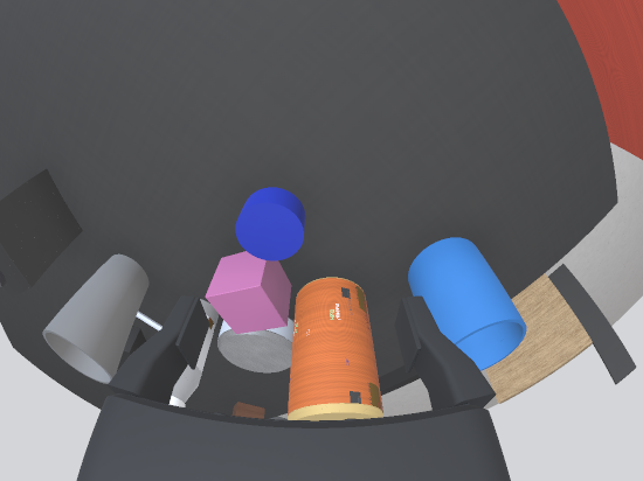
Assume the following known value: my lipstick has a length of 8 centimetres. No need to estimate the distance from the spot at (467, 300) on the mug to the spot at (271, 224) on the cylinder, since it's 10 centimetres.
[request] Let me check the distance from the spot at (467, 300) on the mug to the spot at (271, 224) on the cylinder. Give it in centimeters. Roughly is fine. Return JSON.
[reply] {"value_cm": 10}
